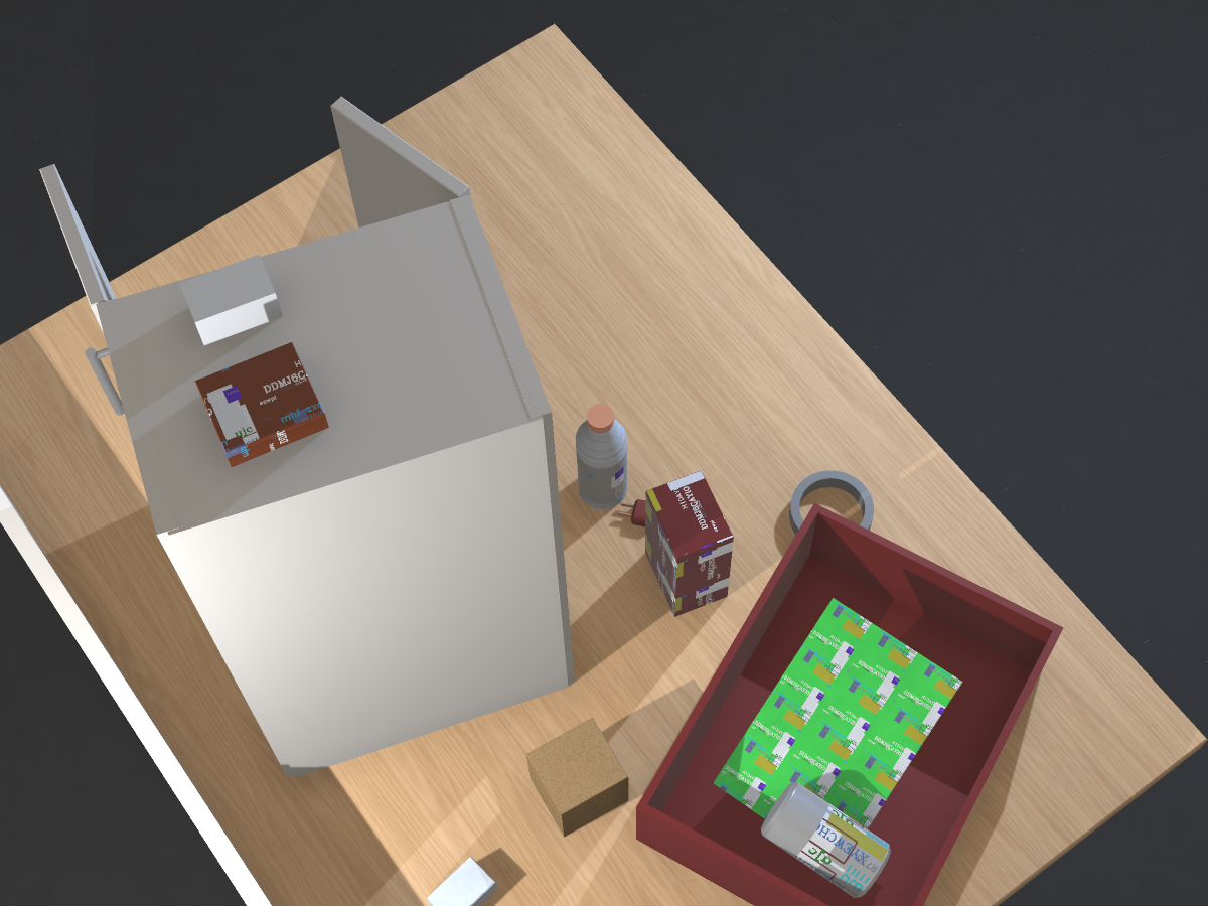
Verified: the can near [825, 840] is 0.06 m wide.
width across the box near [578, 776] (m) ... 0.08
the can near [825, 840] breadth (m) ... 0.06
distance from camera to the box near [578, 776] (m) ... 1.88
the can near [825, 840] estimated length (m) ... 0.12
